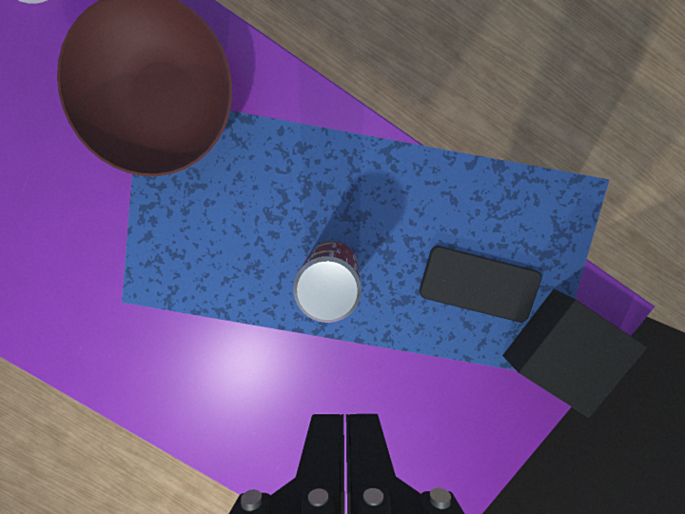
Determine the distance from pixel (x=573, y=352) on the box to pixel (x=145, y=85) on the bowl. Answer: 59.1cm
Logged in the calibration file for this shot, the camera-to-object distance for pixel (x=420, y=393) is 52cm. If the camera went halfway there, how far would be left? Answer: That comes to 26cm.
